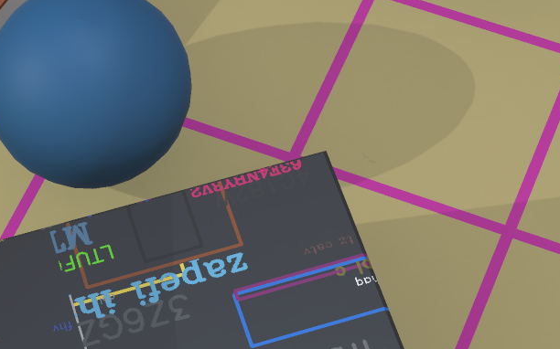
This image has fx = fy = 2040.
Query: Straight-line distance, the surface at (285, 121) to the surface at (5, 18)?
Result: roughly 6 cm
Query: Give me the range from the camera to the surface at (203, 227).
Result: roughly 36.3 cm
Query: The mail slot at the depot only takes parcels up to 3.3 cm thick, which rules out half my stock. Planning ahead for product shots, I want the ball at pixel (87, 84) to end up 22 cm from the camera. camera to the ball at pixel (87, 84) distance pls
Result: roughly 37.1 cm
